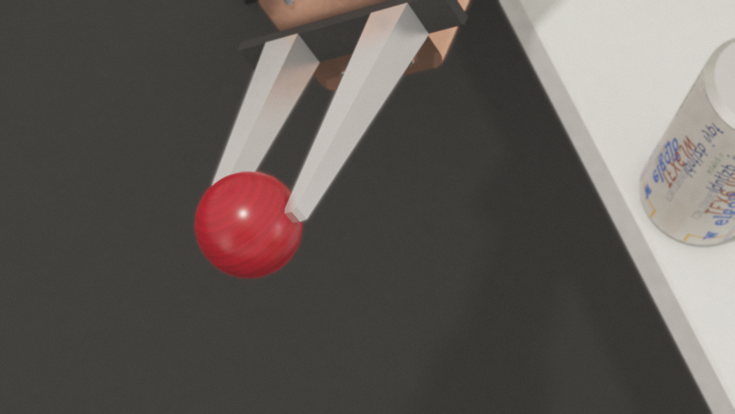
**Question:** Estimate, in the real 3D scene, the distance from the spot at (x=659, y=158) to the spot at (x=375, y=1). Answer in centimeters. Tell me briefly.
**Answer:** Around 25.5 centimetres.

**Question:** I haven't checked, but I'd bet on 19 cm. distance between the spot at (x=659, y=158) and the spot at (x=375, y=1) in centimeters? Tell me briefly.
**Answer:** Around 25.5 centimetres.

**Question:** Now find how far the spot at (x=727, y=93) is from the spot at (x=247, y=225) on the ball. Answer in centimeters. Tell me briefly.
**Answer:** Close to 29.7 centimetres.

